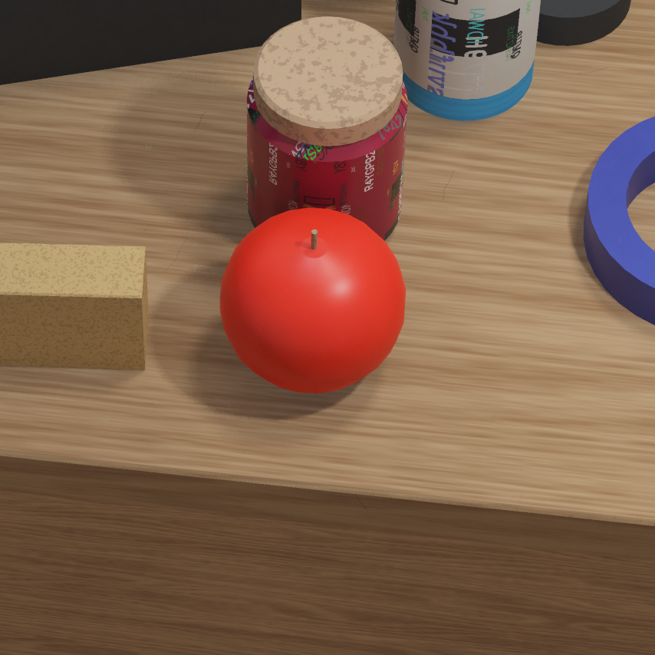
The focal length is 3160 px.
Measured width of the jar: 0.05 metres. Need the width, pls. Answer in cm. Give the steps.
True span ≈ 5.0 cm, as given
There's nothing to calculate: the width is 5.0 cm.
